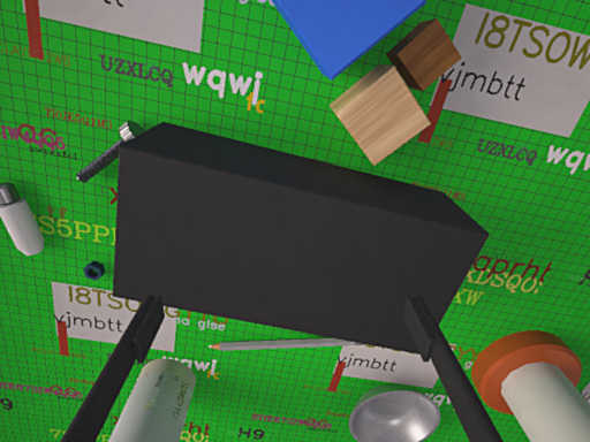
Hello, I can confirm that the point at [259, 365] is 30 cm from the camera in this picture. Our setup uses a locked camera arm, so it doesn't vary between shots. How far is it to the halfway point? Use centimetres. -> 15
